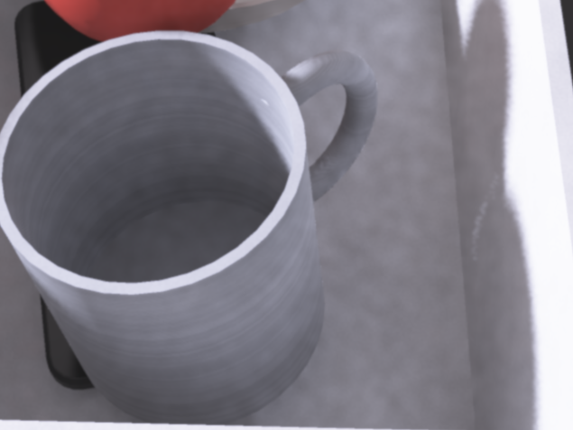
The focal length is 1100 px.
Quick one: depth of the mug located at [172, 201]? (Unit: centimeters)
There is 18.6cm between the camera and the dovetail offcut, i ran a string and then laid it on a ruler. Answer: Approx. 37.6cm
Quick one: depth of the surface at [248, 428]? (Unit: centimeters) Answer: Approx. 24cm
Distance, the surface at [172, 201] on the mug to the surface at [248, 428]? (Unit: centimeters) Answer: Approx. 14.8cm
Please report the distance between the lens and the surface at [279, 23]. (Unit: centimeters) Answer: Approx. 43.3cm
